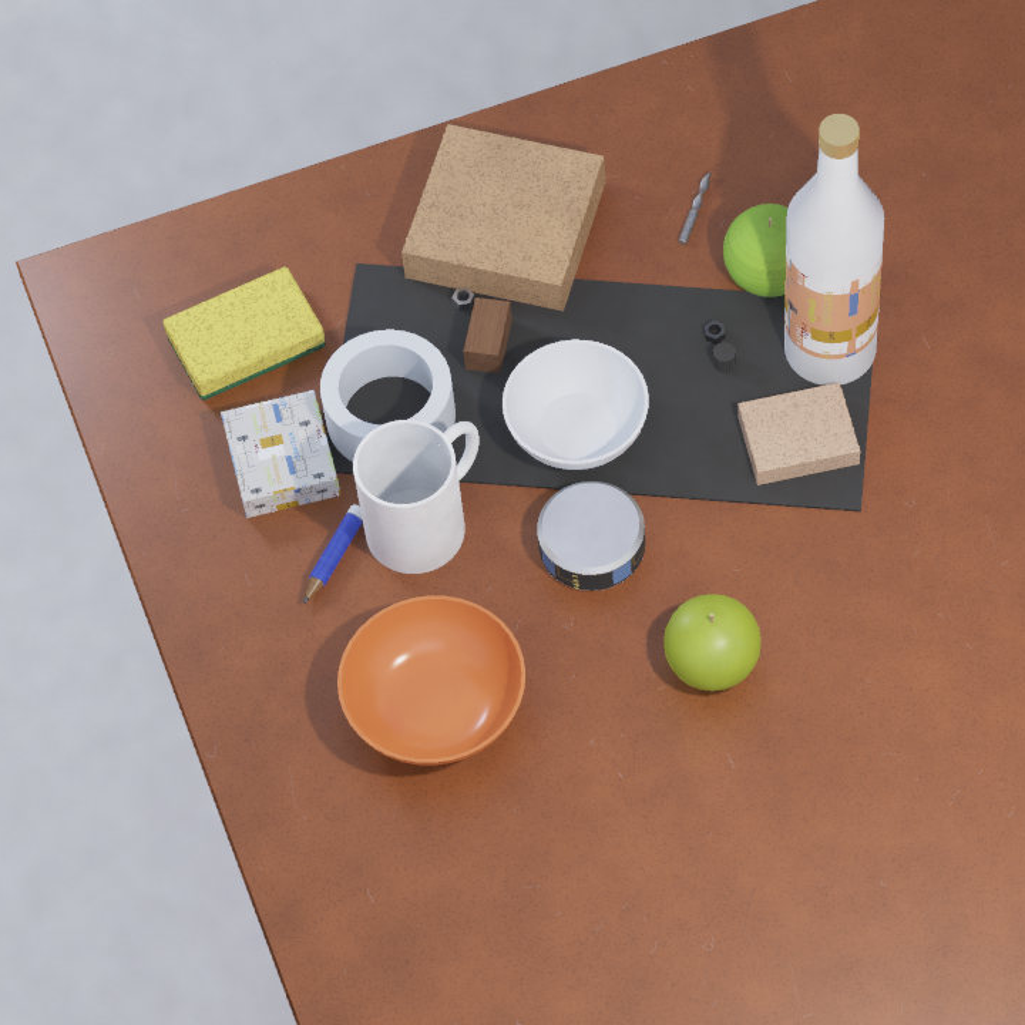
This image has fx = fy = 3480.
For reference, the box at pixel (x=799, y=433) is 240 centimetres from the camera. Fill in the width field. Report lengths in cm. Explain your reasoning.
Distance from the camera = 240.0 cm (from the question)
Edge pixels: (746, 444), (850, 423)
Span in the image = √((850 - 746)² + (444 - 423)²) = 106 px
Physical span = distance from the camera × span in the image / focal length = 240.0 × 106 / 3480 = 7.3 cm
